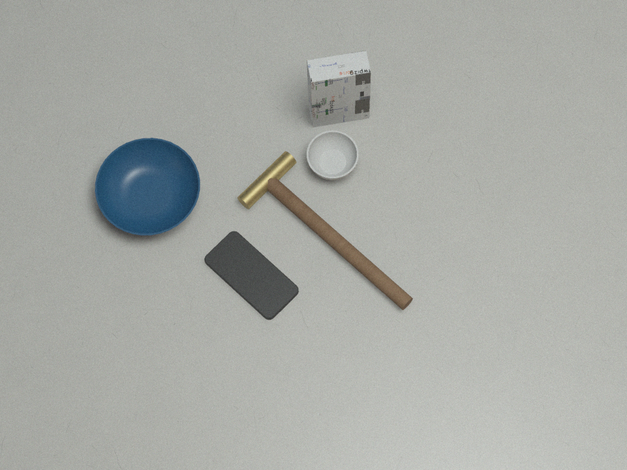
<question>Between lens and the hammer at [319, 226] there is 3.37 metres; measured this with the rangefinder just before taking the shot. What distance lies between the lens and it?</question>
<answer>3.37 metres.</answer>
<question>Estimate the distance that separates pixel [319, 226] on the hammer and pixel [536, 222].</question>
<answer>I get 0.44 metres.</answer>
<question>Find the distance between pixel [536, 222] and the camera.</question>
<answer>It's 3.4 metres away.</answer>
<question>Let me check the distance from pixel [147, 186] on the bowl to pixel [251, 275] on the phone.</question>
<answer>0.29 metres</answer>
